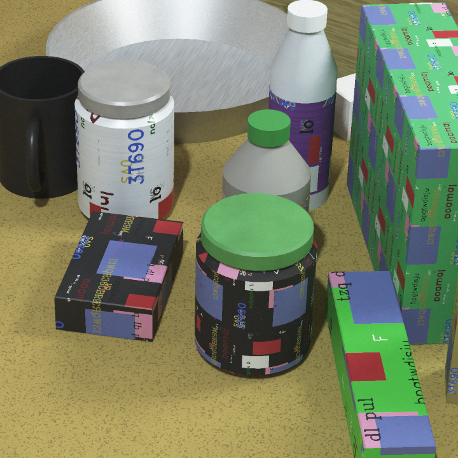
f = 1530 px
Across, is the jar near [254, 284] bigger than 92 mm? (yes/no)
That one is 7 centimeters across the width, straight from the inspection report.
No
